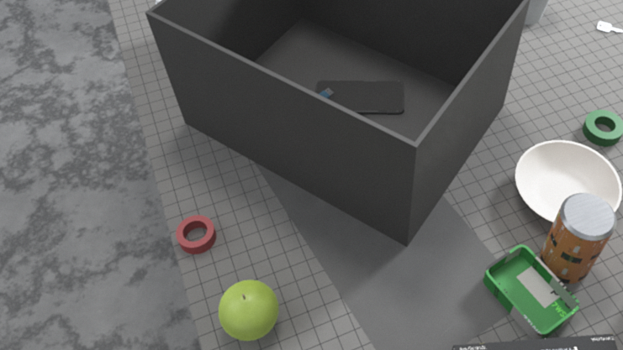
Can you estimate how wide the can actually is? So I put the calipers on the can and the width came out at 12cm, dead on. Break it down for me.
Real size = 12.0 cm, as given
No estimate is needed, so the answer is 12.0 cm.
